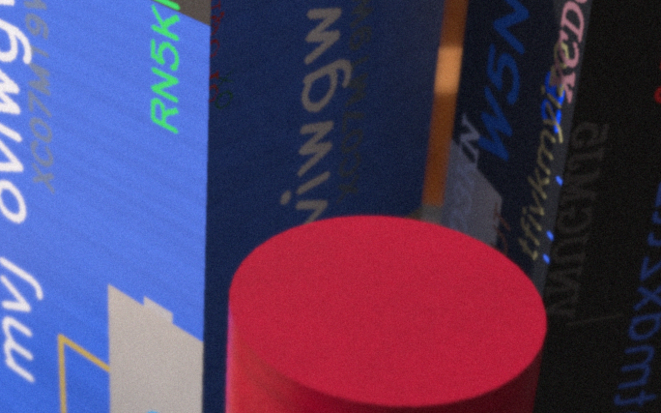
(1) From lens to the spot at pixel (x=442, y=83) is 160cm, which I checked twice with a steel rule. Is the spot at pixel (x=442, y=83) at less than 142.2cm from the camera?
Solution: No
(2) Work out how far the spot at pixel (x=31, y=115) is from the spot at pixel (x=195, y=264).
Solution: 5.1cm
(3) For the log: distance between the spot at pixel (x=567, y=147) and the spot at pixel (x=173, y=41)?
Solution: 7.6cm
